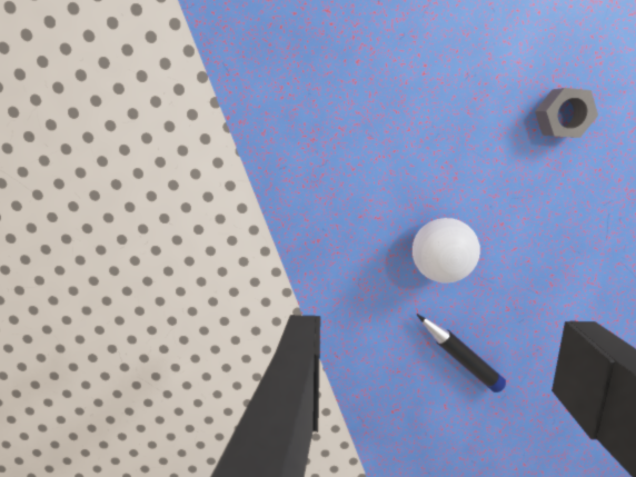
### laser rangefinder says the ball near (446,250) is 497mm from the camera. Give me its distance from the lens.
497mm

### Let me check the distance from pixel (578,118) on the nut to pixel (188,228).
Approximately 472mm

